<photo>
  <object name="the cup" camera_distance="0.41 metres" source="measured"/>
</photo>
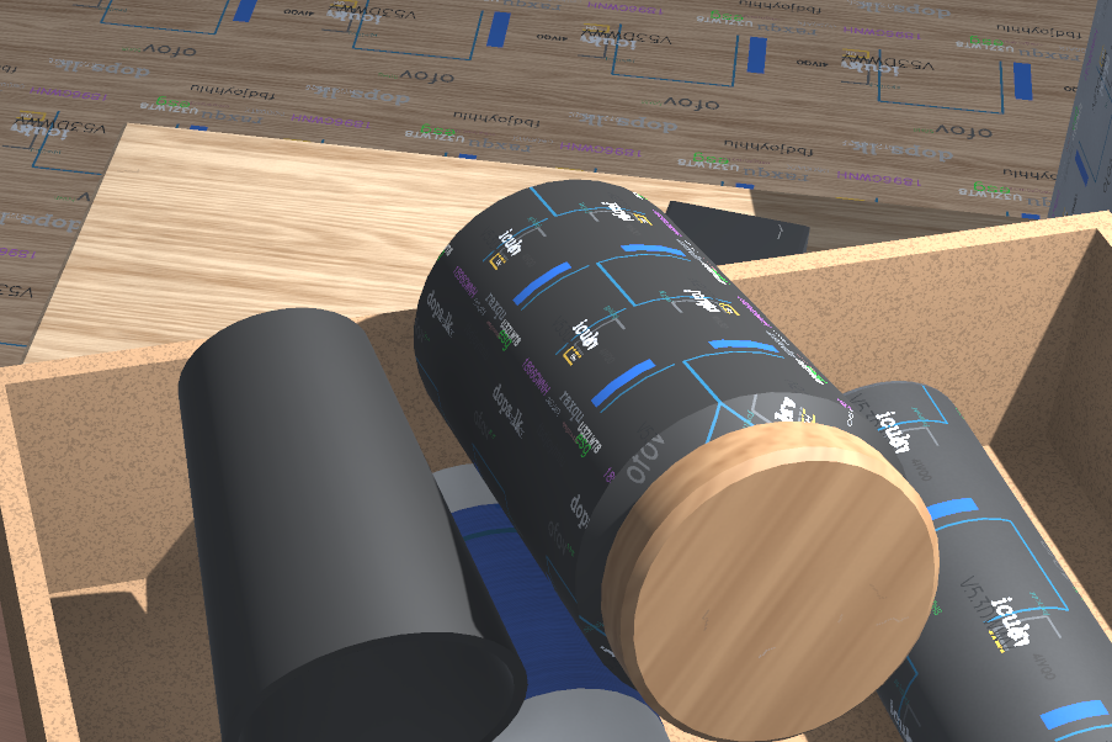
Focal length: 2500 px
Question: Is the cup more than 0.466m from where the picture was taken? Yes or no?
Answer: no

